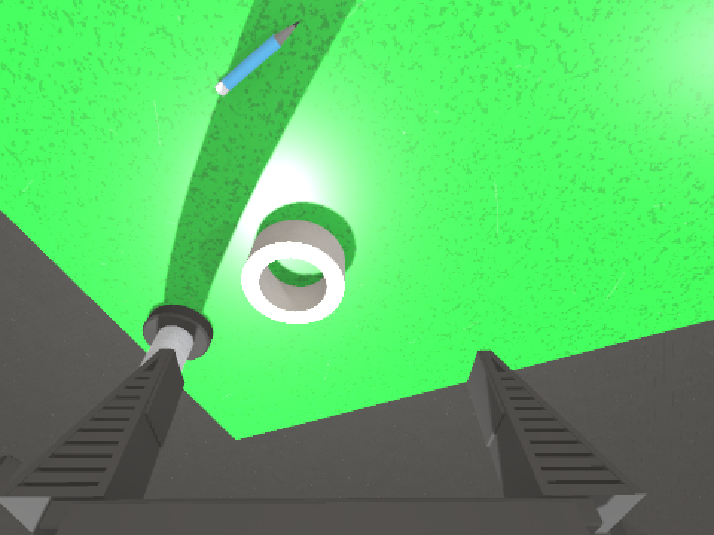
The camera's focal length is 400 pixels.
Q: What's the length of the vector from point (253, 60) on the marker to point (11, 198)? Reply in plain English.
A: They're about 32.5 cm apart.
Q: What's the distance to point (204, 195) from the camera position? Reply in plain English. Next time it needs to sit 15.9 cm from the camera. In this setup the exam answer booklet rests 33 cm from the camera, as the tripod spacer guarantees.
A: About 42.9 cm.
